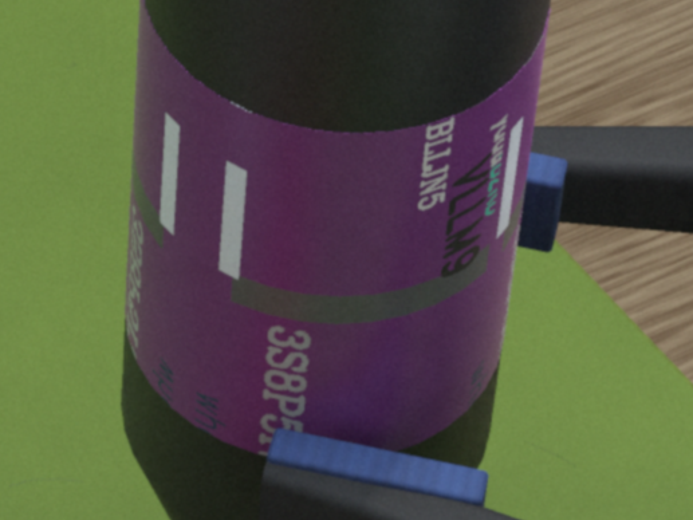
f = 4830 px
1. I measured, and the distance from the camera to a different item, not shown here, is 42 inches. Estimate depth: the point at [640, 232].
~75.9 inches
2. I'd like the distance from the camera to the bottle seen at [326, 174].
~27.3 inches
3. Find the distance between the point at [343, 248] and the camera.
~27.8 inches
